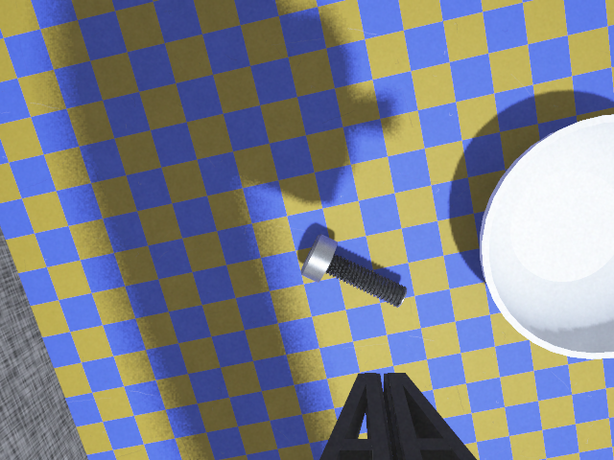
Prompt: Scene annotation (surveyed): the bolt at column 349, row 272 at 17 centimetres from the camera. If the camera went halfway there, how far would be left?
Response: 8.5 centimetres

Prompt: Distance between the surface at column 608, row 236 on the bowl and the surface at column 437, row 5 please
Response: 11.4 centimetres

